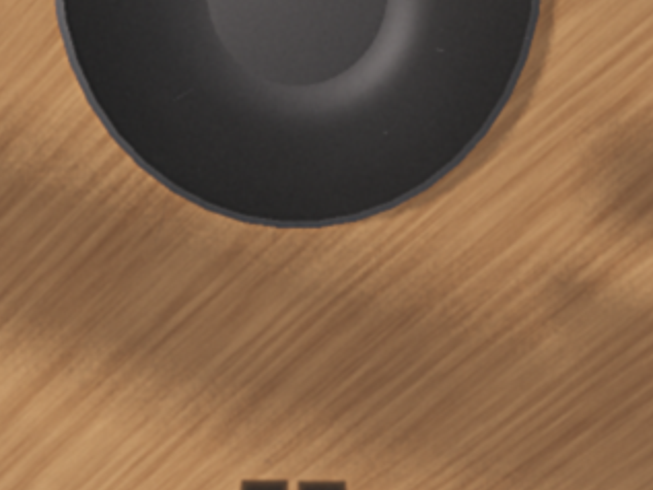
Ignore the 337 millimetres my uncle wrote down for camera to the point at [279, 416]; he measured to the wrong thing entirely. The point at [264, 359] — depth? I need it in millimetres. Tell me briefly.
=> Measured from the camera, the point at [264, 359] is 368 millimetres away.
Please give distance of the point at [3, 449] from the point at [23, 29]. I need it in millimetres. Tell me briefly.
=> Going straight from the point at [3, 449] to the point at [23, 29] covers 201 millimetres.
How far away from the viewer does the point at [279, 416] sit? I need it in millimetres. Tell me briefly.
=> Relative to the camera, the point at [279, 416] sits at a depth of 378 millimetres.
